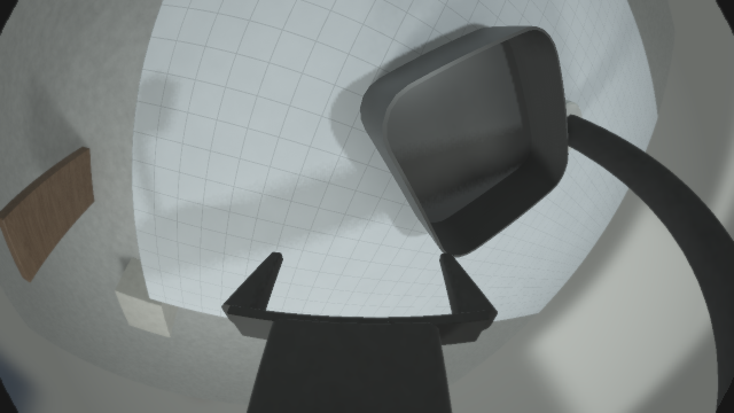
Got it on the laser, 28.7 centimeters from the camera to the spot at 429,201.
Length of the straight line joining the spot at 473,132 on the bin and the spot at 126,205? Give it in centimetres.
149.1cm
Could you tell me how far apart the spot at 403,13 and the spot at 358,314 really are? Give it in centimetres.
40.2cm
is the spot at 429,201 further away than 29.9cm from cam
Nope
